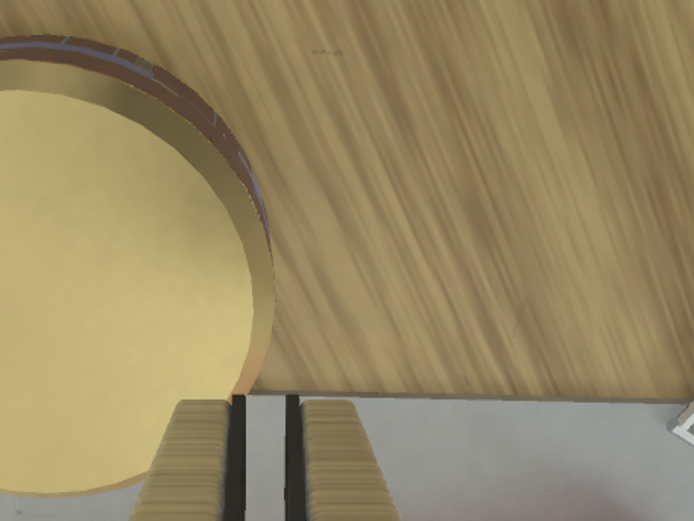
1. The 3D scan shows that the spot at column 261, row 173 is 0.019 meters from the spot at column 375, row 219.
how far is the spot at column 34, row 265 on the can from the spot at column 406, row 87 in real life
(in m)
0.059 m.
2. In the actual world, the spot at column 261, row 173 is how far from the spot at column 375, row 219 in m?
0.019 m.
